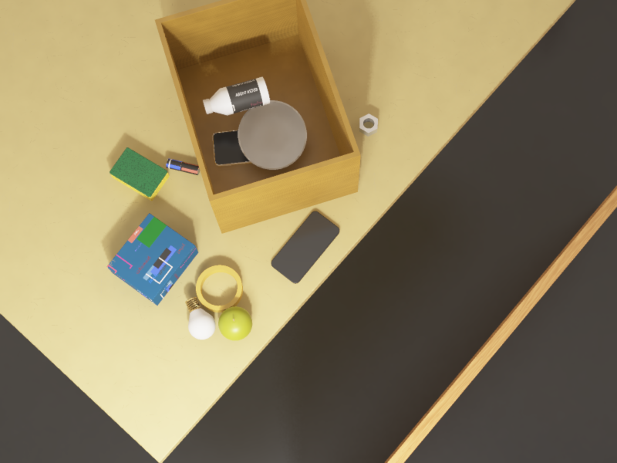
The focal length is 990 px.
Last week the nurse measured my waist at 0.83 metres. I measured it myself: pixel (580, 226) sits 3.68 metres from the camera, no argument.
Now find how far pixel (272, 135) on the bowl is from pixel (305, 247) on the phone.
Roughly 0.31 metres.

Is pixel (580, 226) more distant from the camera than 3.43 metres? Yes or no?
Yes.

